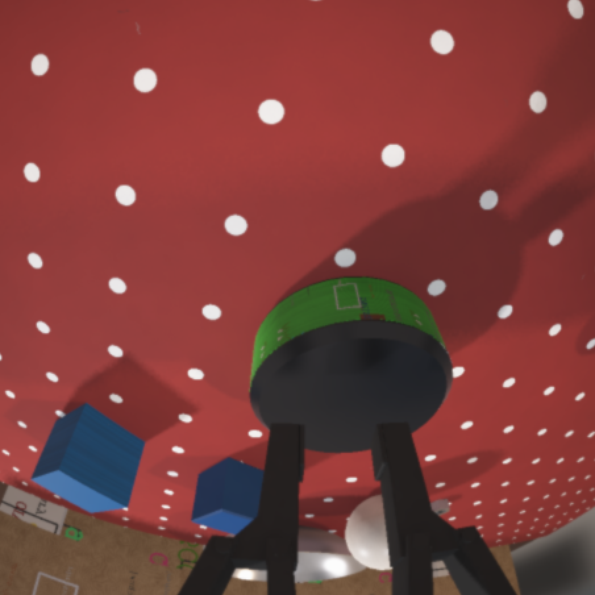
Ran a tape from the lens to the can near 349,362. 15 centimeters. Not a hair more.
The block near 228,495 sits 24.9 centimeters from the camera.
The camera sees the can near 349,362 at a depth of 15 centimeters.
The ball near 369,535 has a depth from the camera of 27.7 centimeters.
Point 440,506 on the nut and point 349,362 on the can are 31.6 centimeters apart.
